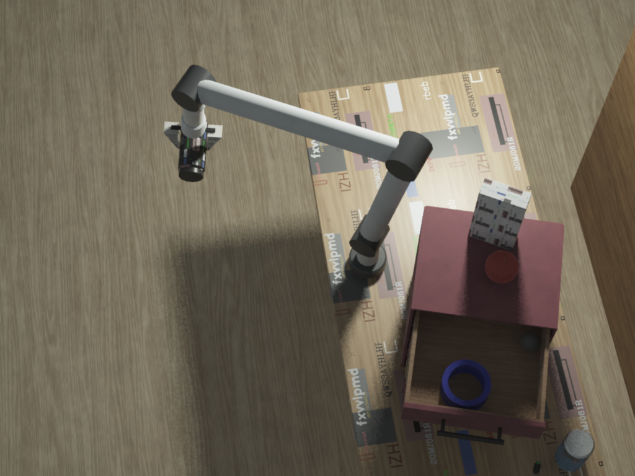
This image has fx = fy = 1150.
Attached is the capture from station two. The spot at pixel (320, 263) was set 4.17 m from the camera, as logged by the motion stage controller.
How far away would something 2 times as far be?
8.34 m.
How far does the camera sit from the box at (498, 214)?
2.62 m.
